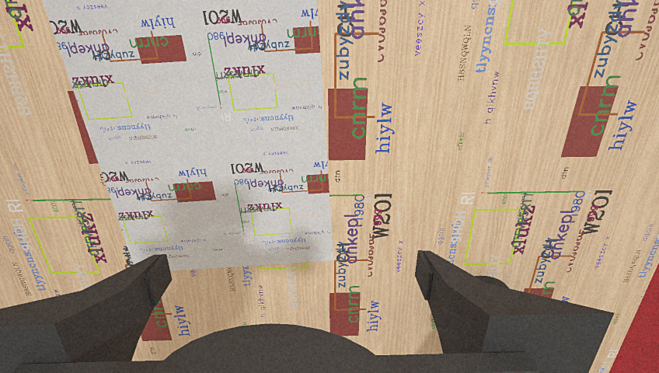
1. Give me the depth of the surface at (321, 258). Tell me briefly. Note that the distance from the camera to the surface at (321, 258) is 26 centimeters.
26 centimeters from the camera.
